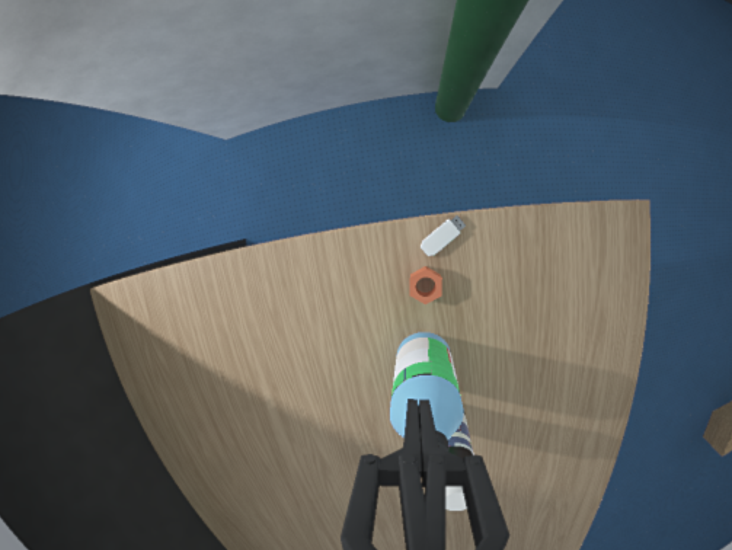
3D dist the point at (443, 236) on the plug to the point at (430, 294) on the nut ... 61 mm
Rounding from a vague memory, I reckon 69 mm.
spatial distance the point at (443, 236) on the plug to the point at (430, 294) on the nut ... 61 mm
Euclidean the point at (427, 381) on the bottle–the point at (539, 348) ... 176 mm
